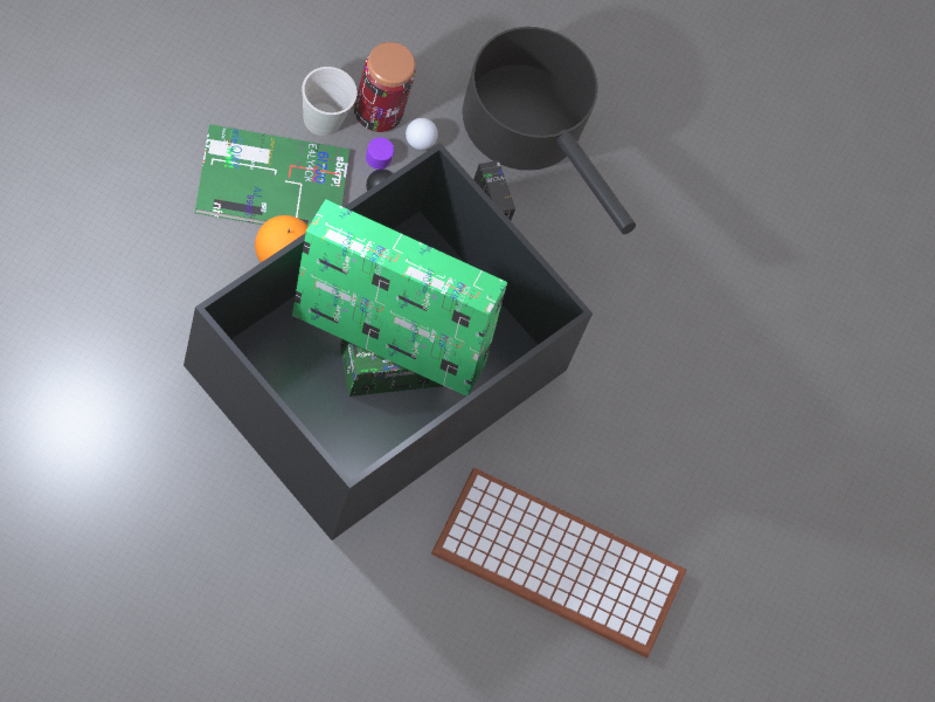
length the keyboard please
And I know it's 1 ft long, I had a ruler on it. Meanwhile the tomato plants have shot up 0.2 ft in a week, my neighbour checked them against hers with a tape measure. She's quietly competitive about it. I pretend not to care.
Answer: 1 ft
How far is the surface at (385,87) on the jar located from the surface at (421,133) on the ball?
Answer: 0.3 ft
